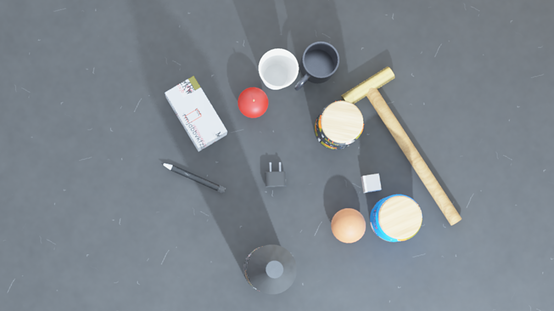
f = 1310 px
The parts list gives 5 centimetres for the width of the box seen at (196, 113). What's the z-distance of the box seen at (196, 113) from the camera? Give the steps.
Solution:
Actual size = 5.0 cm (as stated)
Edge pixels: (181, 122), (210, 104)
Apparent size = √((210 - 181)² + (122 - 104)²) = 34 px
Depth = focal length × actual size / apparent size = 1310 × 5.0 / 34 = 192.6 cm
